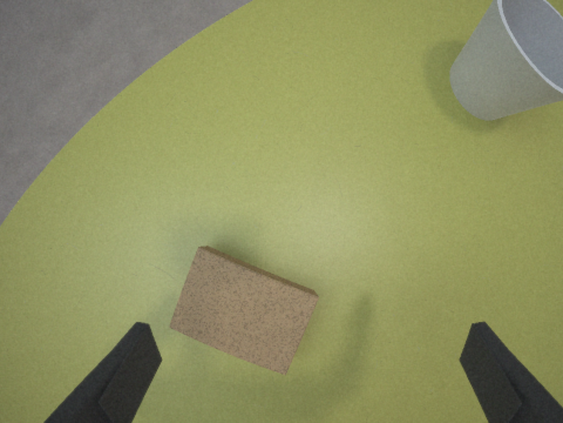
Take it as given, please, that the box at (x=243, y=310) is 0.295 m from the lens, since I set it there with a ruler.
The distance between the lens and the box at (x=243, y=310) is 0.295 m.
